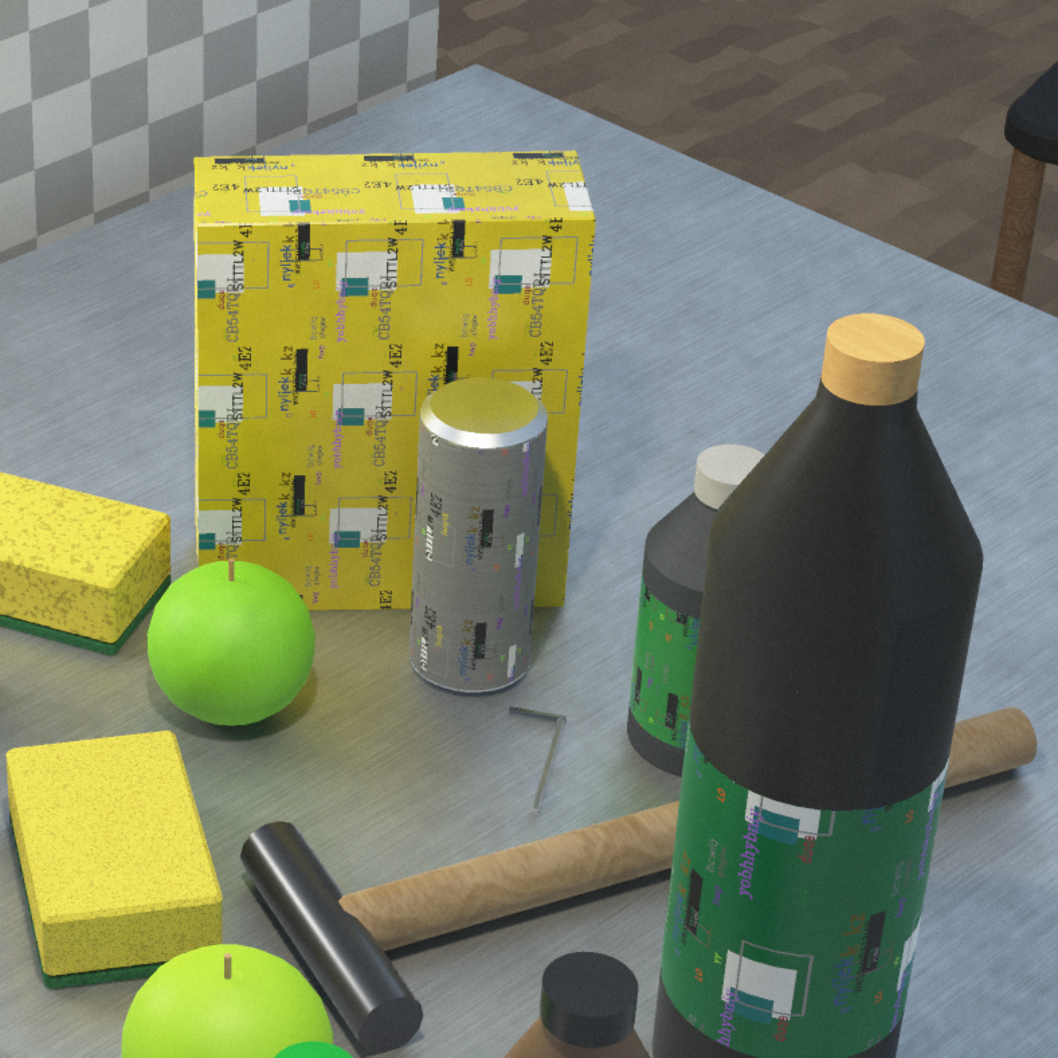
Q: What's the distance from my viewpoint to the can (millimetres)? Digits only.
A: 1242
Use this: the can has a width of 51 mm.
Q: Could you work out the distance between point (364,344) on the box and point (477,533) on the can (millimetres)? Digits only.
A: 96
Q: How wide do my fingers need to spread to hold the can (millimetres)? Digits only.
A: 51
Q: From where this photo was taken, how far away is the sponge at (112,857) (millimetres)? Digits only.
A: 1146
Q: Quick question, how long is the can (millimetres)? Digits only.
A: 139
